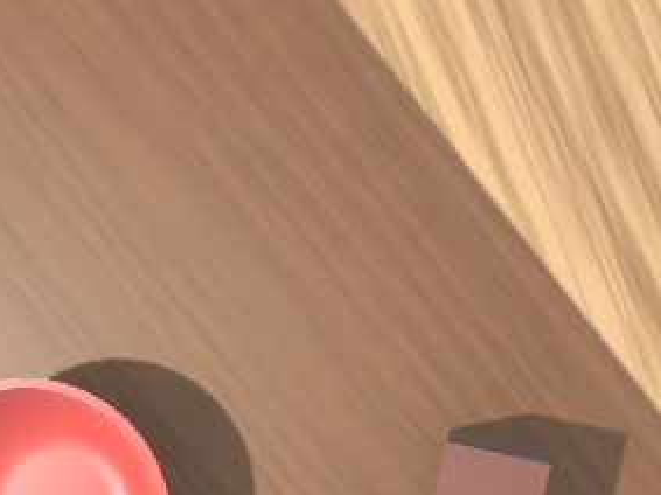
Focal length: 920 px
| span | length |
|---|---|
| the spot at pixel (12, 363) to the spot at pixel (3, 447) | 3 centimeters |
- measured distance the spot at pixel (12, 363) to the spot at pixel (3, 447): 3 centimeters
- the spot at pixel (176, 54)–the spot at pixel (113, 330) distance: 10 centimeters
